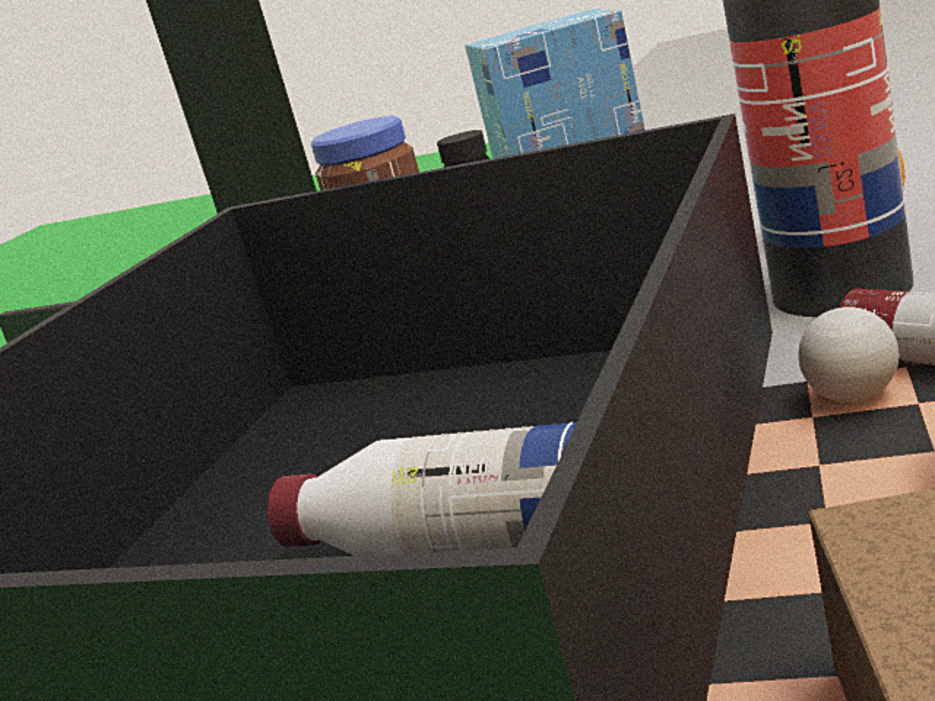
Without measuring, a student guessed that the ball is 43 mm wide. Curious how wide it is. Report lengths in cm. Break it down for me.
Distance ≈ 50.4 cm
Edge pixels: (798, 355), (897, 355)
Size in the image = 897 - 798 = 99 px
Focal length ≈ 1150 px
Actual size = distance × size in the image / focal length = 50.4 × 99 / 1150 = 4.3 cm
